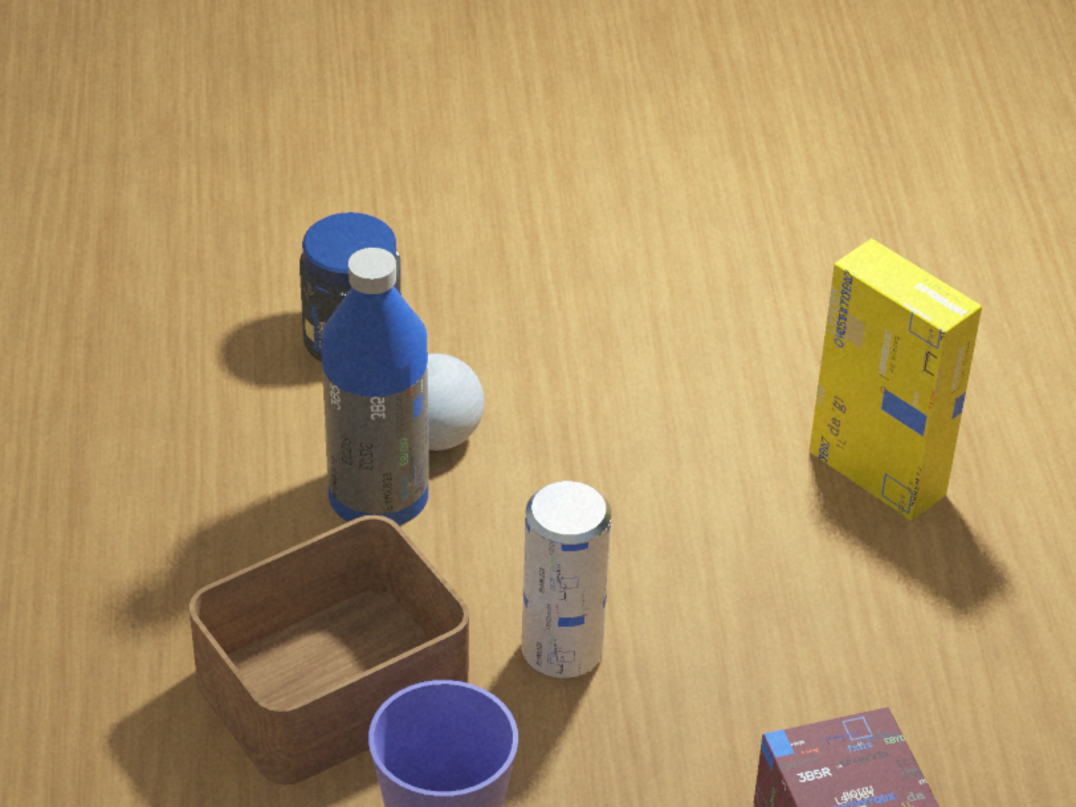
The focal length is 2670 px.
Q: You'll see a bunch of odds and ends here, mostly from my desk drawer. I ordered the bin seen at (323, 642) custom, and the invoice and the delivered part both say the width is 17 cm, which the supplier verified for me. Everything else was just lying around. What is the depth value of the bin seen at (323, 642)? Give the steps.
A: True size ≈ 17.0 cm, as given
Opposite edges: (211, 704), (450, 588)
Size in pixels = √((450 - 211)² + (704 - 588)²) = 266 px
Distance = focal length × true size / size in pixels = 2670 × 17.0 / 266 = 170.6 cm
